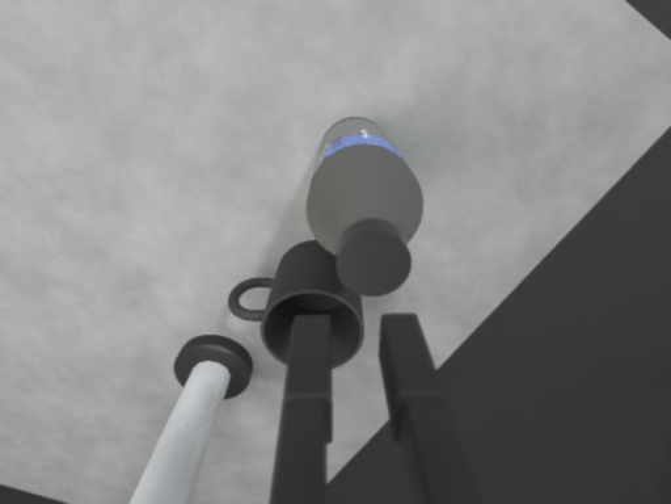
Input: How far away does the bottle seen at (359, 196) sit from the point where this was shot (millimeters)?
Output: 163 mm.
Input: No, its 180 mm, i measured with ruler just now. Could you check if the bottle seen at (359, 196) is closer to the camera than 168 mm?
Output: Nope.
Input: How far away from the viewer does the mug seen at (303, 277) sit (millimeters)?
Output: 328 mm.
